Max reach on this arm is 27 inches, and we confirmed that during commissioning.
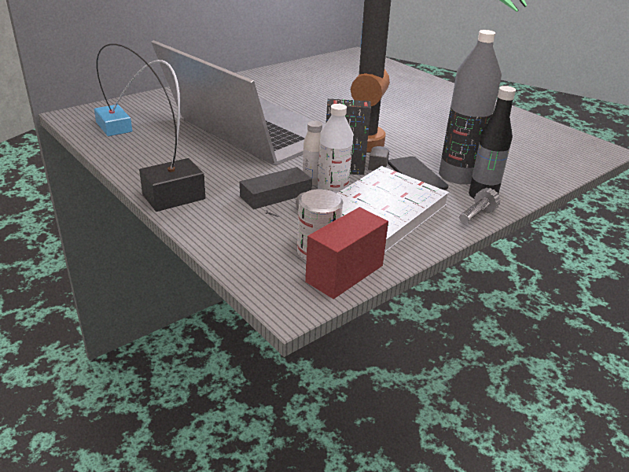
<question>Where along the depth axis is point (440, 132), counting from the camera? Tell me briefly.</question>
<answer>It's 60.3 inches away.</answer>
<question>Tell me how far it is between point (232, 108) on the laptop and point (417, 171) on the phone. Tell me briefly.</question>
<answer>That's roughly 16.7 inches.</answer>
